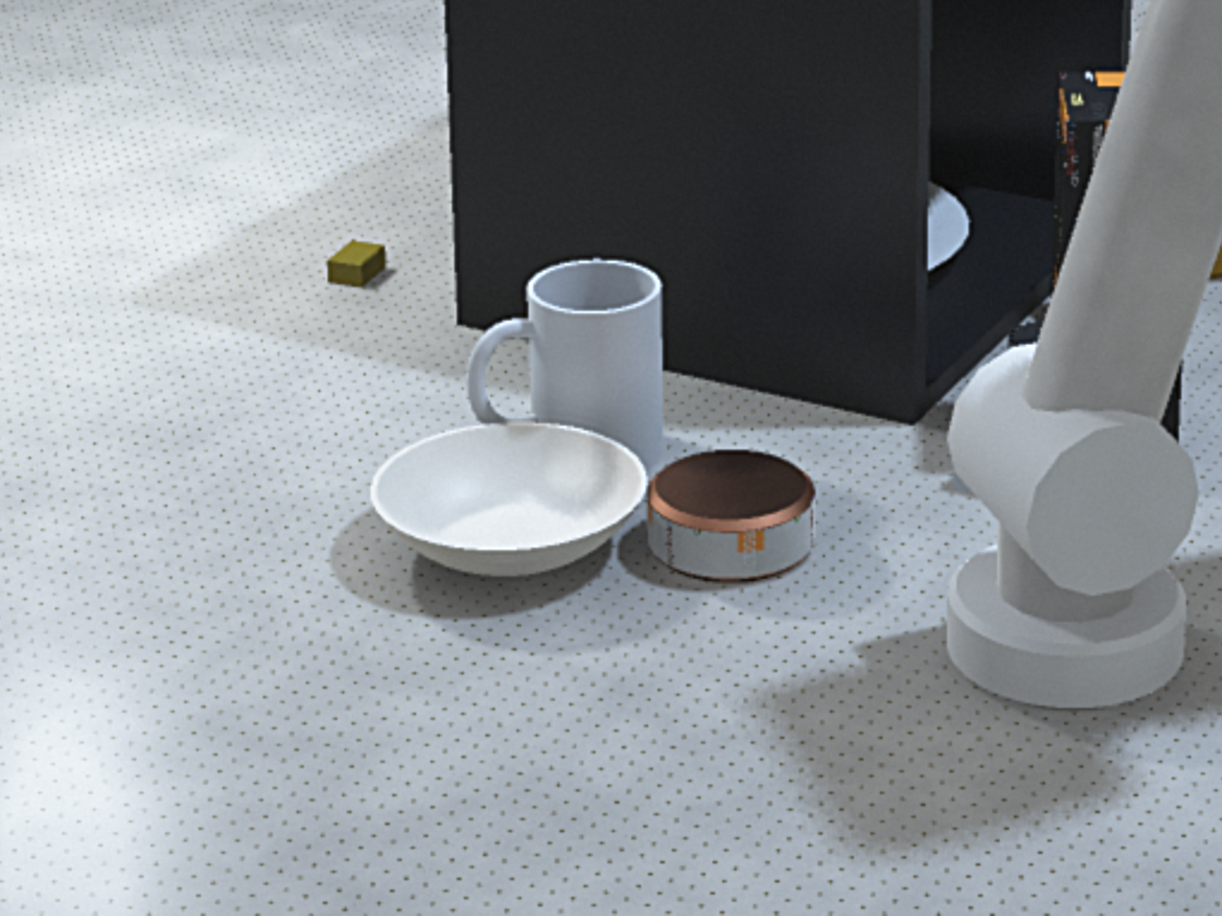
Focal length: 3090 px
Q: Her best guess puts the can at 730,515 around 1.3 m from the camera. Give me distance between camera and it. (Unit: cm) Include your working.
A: Physical span ≈ 8.2 cm
Edges: (649, 516), (814, 516)
Span in the image = 814 − 649 = 165 px
Depth = focal length × physical span ÷ span in the image = 3090 × 8.2 ÷ 165 = 153.6 cm
